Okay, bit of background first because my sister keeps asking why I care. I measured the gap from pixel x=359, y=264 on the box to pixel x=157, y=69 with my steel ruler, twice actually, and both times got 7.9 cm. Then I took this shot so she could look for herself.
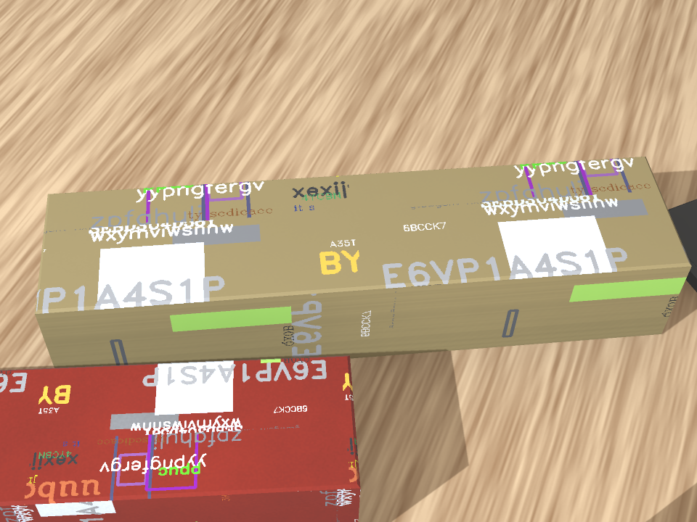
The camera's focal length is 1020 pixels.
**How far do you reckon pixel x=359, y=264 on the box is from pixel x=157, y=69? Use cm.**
7.9

